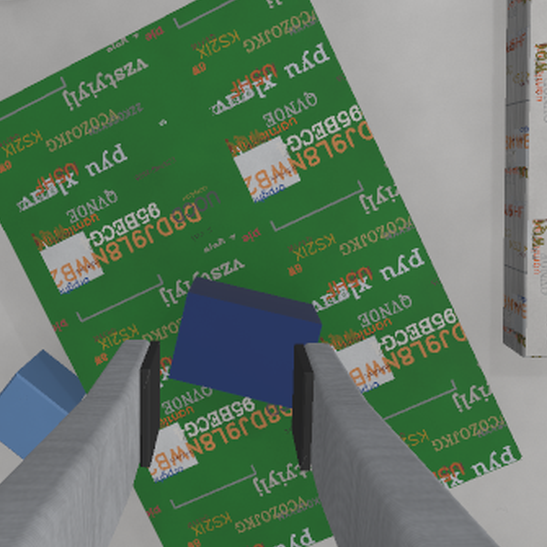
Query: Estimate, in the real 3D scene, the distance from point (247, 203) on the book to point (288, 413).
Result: 9.5cm
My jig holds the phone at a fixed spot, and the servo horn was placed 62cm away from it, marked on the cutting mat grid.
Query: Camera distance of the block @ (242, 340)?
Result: 20cm
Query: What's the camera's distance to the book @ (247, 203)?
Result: 21.7cm
